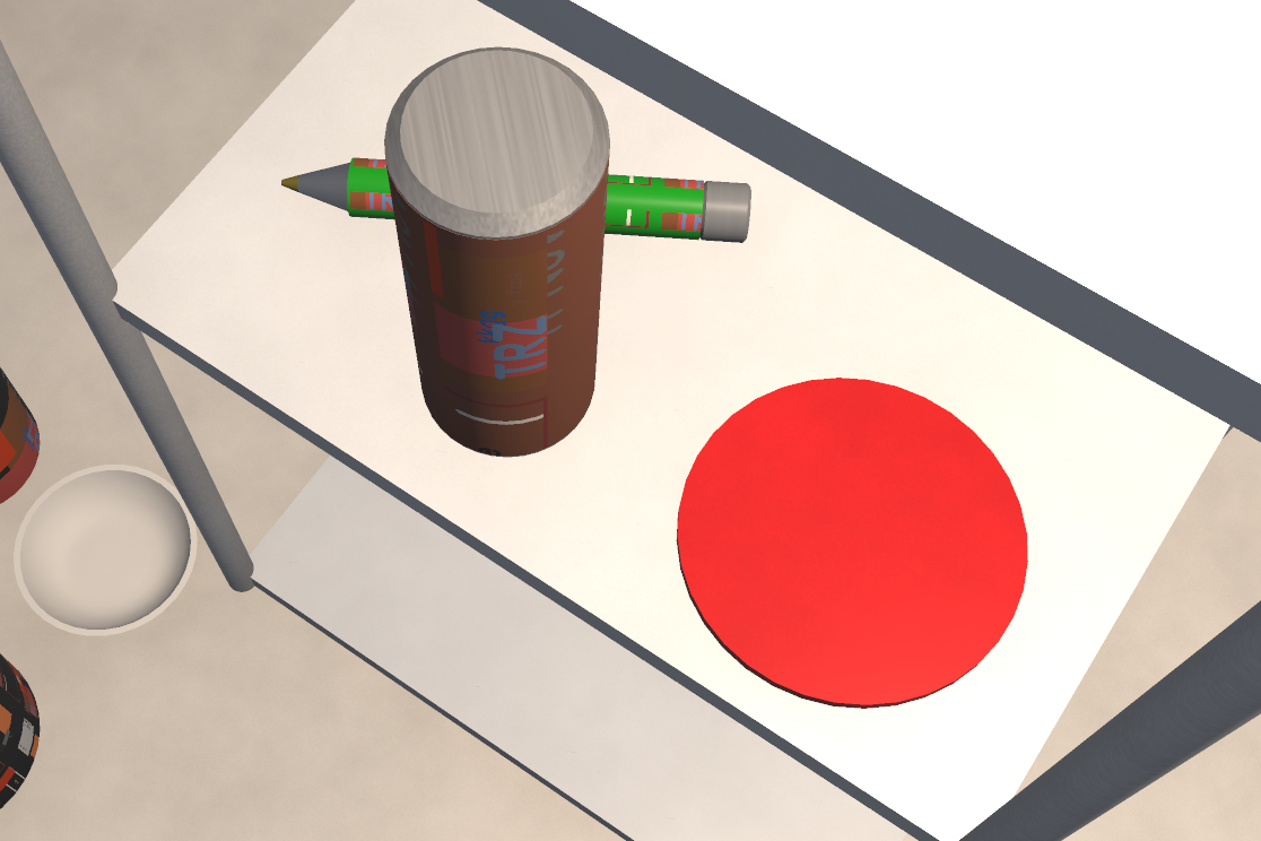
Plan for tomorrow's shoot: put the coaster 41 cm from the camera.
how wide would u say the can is Roughly 5 cm.
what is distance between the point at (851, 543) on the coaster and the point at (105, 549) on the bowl Roughly 41.7 cm.
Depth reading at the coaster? Roughly 48.2 cm.
